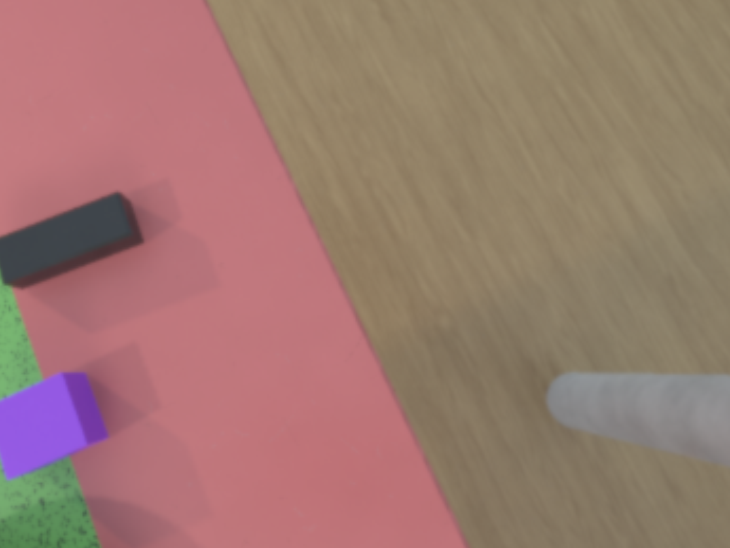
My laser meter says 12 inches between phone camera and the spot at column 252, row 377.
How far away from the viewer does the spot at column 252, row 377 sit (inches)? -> The range from the camera to the spot at column 252, row 377 is 12 inches.
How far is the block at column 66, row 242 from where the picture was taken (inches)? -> Relative to the camera, the block at column 66, row 242 sits at a depth of 11.3 inches.
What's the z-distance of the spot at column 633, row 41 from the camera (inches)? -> The depth at the spot at column 633, row 41 is 52.5 inches.
